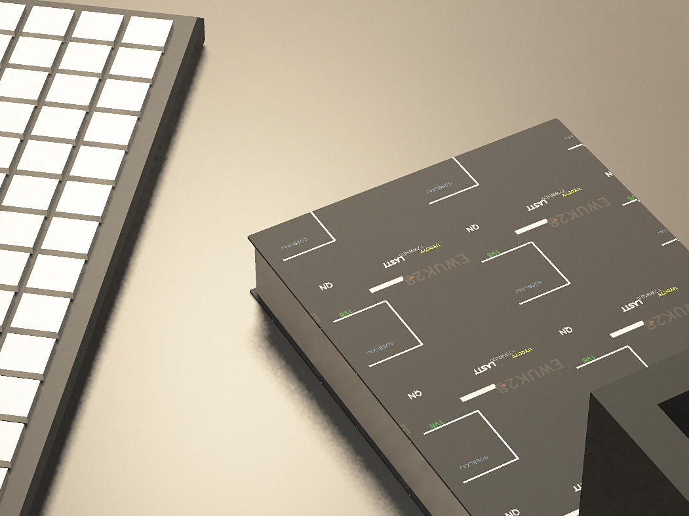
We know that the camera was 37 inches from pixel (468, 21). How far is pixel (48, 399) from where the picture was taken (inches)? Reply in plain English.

The camera is 30 inches from pixel (48, 399).

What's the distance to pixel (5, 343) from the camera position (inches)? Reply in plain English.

The depth is 31 inches.

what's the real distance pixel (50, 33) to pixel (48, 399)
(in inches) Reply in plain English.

It comes to 7 inches.

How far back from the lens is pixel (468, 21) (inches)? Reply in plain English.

That's given as 37 inches.

